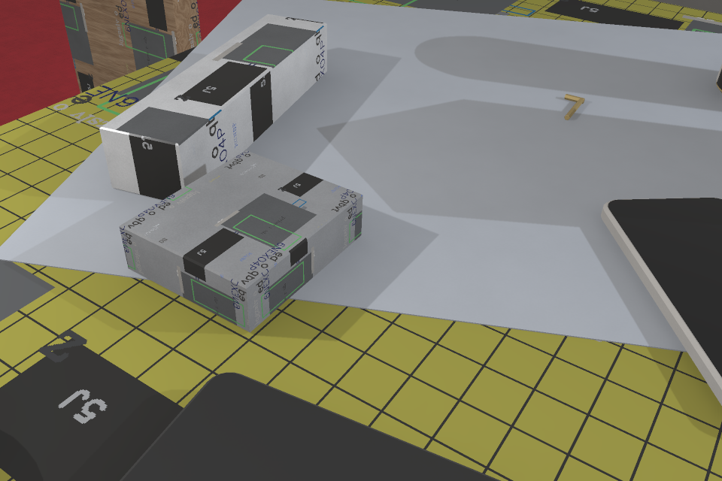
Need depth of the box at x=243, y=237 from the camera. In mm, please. 293
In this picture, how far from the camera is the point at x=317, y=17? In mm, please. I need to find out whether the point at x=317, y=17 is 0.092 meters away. 594
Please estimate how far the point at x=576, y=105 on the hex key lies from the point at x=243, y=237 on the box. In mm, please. 271
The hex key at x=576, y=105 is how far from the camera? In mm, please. 460
